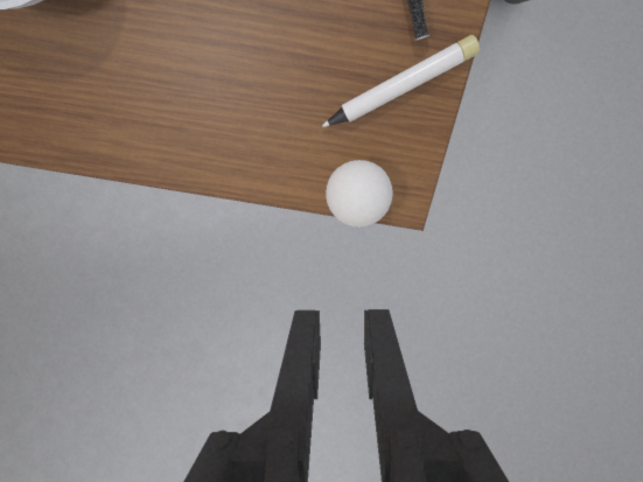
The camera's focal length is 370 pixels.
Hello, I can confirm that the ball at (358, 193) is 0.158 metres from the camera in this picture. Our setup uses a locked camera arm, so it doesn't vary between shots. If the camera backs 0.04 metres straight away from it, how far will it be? 0.198 metres.
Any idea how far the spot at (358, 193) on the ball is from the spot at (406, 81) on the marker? ~0.053 metres.
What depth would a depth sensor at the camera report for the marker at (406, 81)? ~0.157 metres.
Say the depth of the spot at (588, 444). ~1.111 metres.
